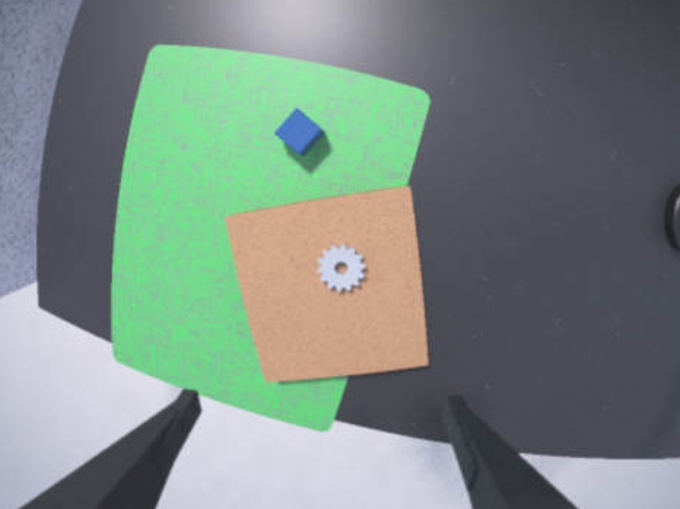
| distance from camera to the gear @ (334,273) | 31.4cm. |
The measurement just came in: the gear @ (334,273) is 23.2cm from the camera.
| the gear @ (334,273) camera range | 23.2cm. |
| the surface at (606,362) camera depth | 26.8cm. |
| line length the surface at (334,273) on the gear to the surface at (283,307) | 4.7cm. |
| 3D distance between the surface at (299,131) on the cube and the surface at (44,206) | 27.2cm. |
